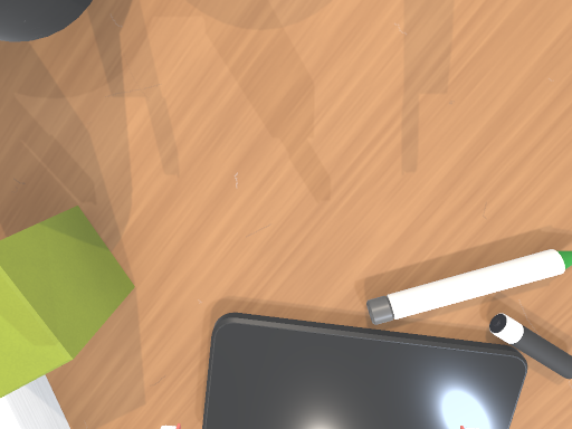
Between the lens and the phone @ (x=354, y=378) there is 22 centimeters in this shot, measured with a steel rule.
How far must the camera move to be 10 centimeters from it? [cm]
12 centimeters

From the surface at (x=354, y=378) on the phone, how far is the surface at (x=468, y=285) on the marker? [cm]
~7.7 centimeters

